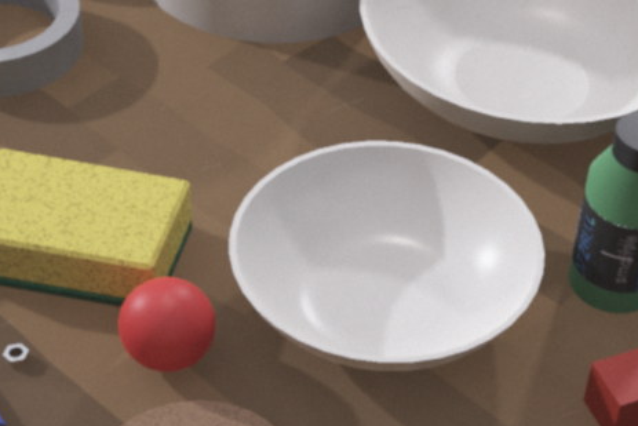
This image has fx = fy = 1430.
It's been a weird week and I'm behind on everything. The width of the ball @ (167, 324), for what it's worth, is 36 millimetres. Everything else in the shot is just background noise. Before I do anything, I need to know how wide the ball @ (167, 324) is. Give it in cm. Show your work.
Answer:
Actual span ~ 3.6 cm (as stated)
Answer: 3.6 cm
